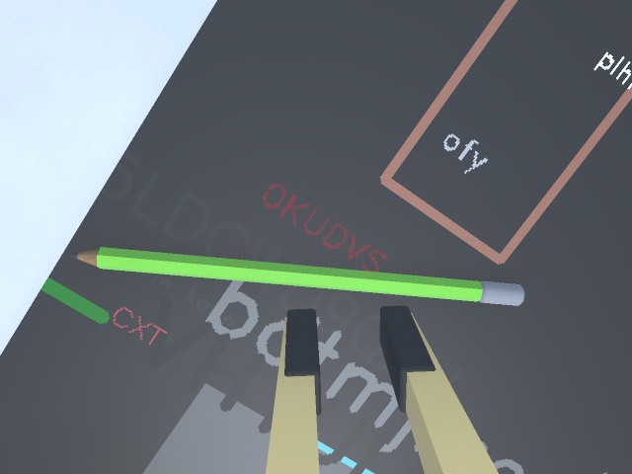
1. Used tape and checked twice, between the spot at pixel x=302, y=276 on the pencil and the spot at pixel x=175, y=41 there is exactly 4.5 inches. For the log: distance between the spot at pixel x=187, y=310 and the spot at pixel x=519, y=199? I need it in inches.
I get 6.4 inches.
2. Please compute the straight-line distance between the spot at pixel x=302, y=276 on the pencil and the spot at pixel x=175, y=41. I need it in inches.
From what you told me, 4.5 inches.
